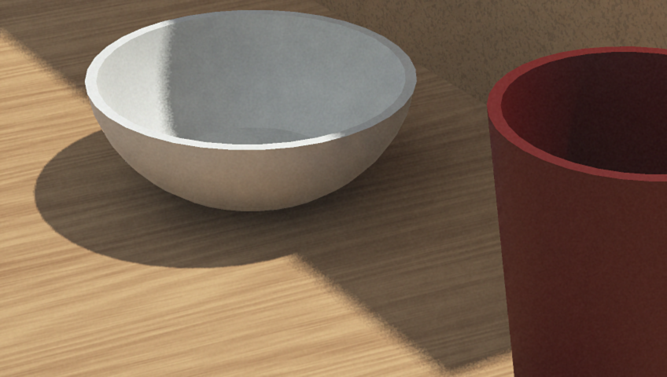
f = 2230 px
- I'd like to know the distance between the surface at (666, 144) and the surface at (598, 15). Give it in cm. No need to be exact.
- 10 cm.
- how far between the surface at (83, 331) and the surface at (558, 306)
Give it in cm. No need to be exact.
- 13 cm.
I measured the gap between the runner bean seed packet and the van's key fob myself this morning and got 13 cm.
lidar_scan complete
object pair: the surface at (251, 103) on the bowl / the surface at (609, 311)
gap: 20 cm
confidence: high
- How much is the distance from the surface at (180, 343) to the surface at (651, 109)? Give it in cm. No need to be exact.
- 13 cm.
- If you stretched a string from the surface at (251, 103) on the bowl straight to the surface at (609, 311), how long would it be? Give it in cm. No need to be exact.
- 20 cm.
